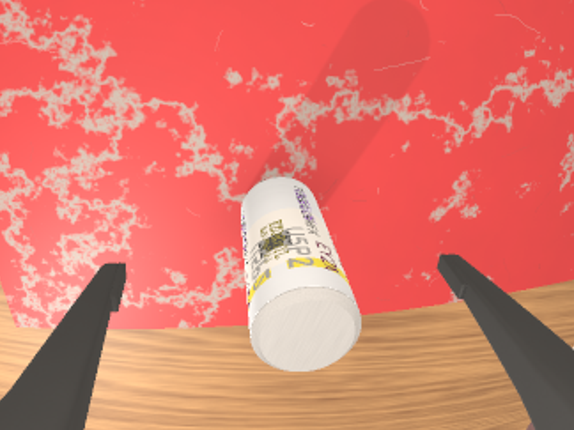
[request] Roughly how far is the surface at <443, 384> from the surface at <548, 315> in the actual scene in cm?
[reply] 12 cm
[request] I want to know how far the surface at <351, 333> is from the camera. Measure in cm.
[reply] 22 cm
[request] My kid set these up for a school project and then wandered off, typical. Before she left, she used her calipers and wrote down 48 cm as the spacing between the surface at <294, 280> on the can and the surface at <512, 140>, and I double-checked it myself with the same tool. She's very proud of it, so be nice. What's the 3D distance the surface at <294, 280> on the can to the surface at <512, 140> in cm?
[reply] 48 cm
